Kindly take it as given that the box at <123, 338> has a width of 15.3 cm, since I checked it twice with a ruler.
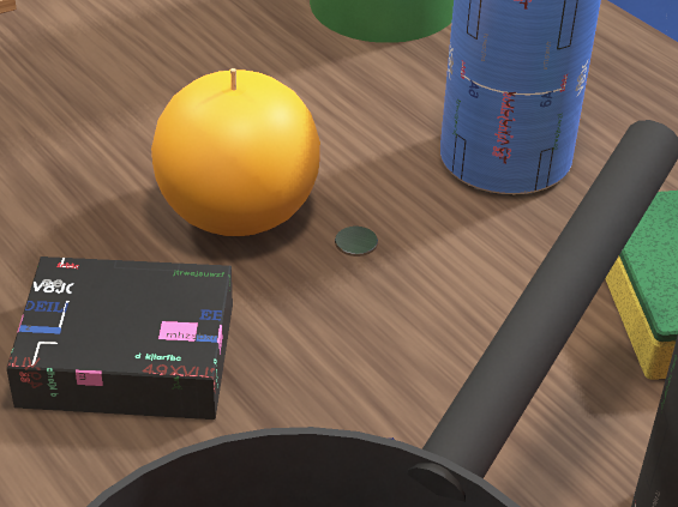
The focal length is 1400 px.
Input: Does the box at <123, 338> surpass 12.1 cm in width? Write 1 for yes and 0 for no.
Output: 1
